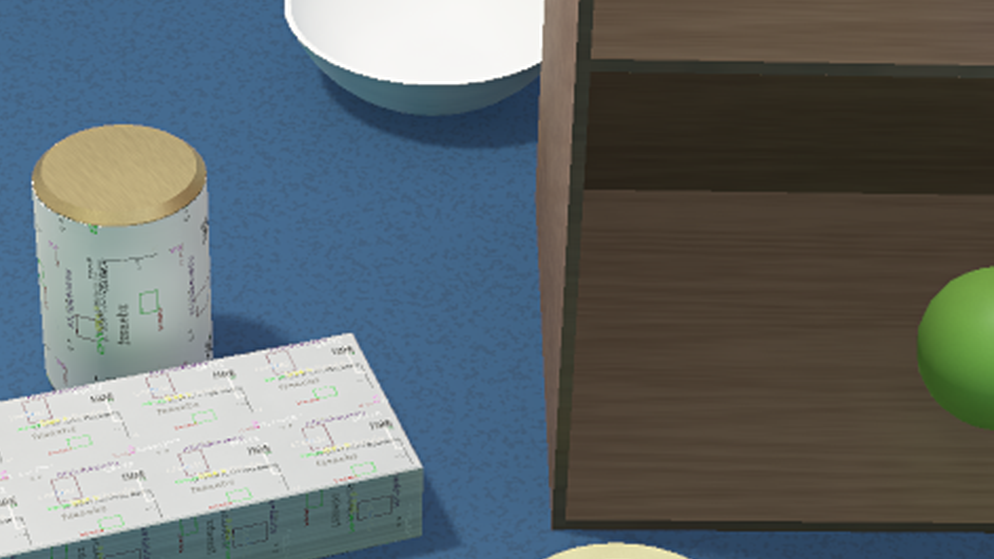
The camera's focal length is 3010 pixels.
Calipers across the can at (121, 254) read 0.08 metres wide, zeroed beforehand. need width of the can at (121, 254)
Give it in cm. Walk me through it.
Real span = 8.0 cm, as given
No estimate is needed, so the answer is 8.0 cm.
